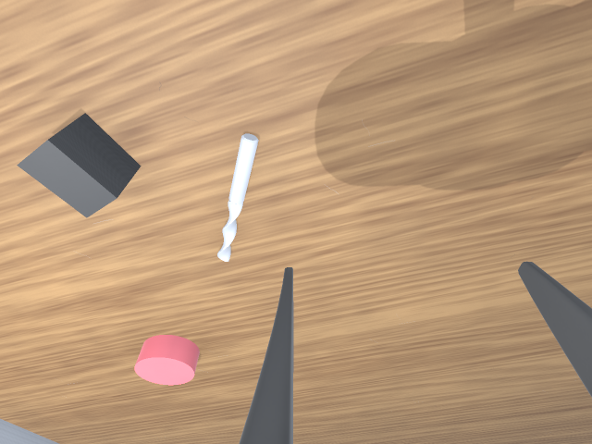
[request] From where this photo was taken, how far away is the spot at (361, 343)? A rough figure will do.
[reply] 14 inches
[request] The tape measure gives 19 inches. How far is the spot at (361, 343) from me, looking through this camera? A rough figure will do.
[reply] 19 inches
